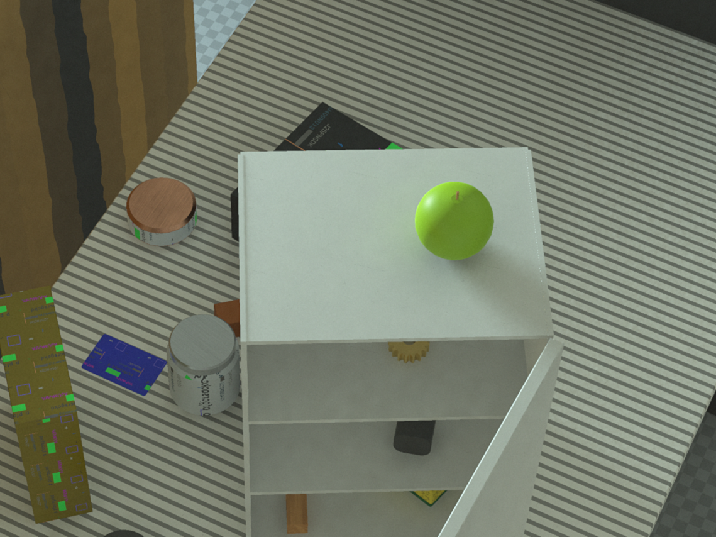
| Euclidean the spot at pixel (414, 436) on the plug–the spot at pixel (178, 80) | 1.27 meters |
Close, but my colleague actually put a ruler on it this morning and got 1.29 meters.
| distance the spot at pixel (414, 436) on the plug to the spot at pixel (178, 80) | 1.29 meters |
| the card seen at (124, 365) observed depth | 2.35 meters |
